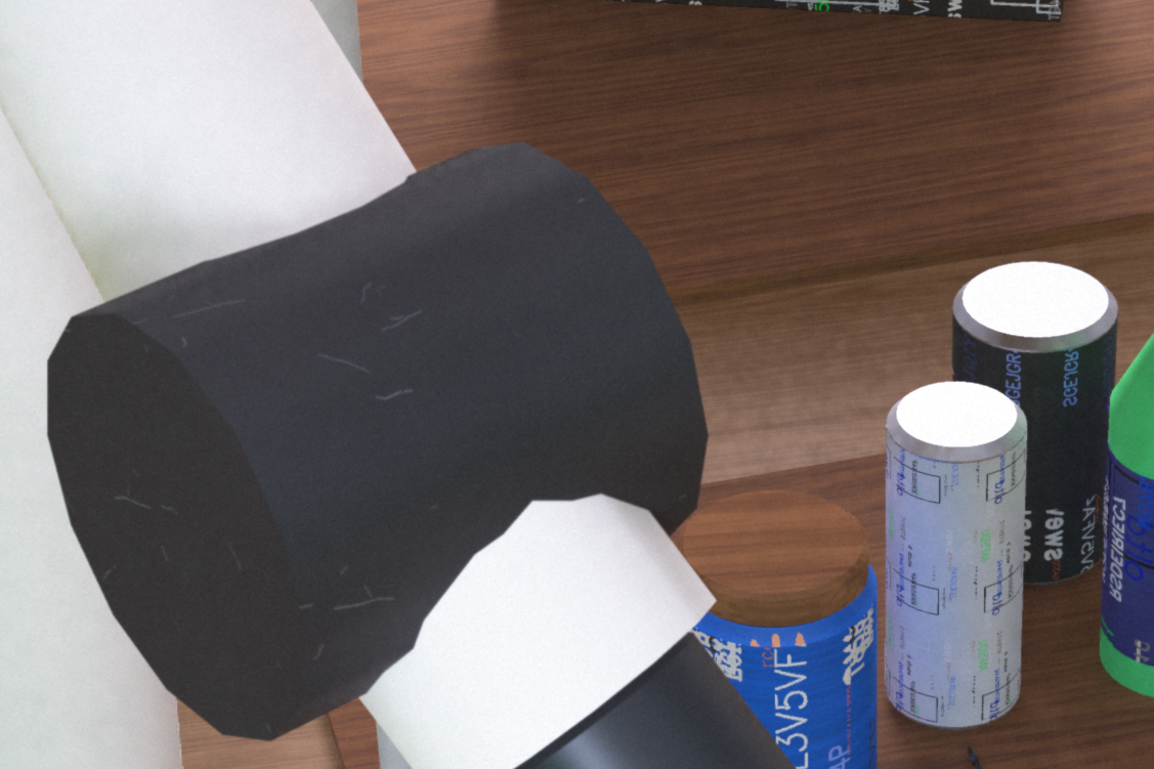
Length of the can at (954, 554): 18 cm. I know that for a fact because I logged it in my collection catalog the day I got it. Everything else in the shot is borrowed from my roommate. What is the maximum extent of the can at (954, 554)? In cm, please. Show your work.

Real span = 18.0 cm (given)
Answer: 18.0 cm
